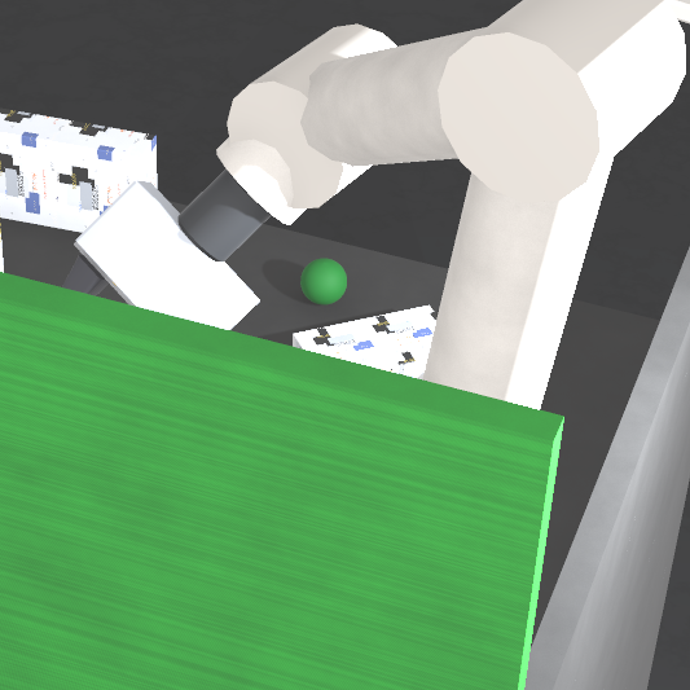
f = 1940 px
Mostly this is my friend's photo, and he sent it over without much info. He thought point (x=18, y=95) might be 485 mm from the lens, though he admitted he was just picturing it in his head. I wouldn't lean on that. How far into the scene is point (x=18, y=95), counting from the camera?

3421 mm

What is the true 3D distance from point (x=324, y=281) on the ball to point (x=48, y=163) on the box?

273 mm

